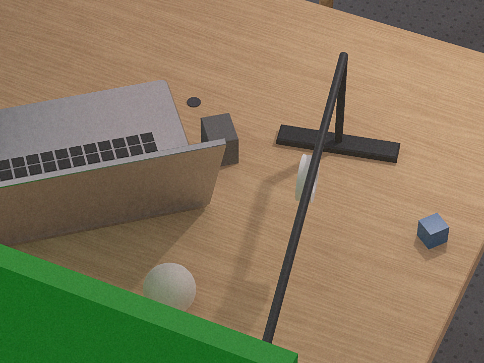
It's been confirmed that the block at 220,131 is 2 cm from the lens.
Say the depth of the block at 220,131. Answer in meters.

Roughly 2 m. The 2 cm figure must have the wrong number or unit.

